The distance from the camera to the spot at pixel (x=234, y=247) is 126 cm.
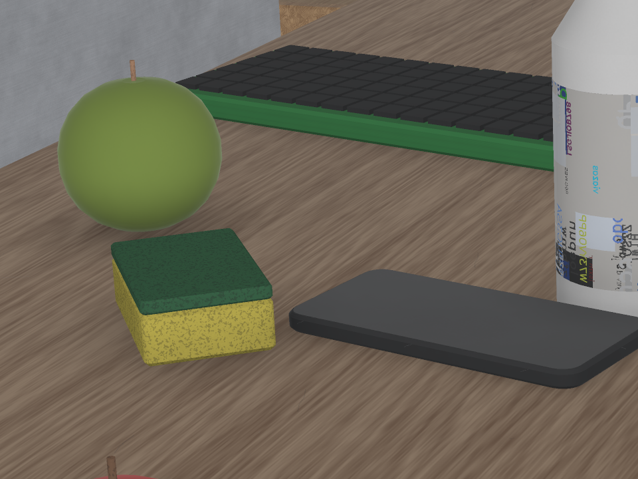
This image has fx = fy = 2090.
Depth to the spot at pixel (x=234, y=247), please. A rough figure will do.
126 cm
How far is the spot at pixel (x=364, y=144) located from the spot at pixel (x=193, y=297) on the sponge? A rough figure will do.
46 cm
